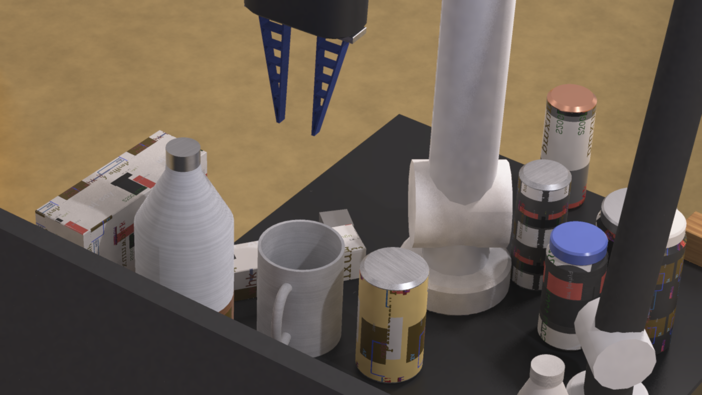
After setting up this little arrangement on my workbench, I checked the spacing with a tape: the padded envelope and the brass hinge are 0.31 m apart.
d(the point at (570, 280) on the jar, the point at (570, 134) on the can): 0.24 m
